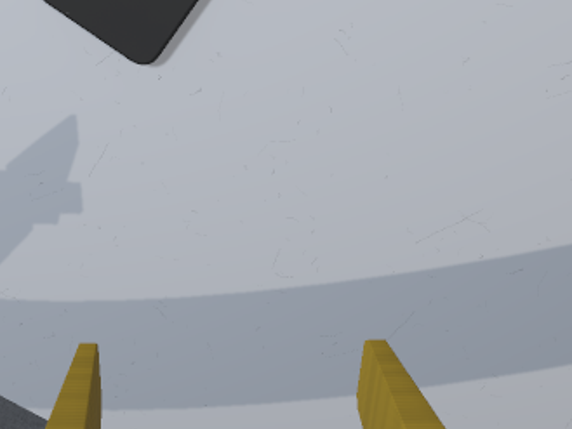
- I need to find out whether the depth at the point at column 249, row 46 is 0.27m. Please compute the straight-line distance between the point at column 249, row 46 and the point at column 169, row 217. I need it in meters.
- 0.11m
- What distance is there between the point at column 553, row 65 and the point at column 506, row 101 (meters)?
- 0.03m
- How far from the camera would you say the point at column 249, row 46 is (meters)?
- 0.36m
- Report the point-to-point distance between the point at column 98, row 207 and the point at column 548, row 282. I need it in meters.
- 0.25m
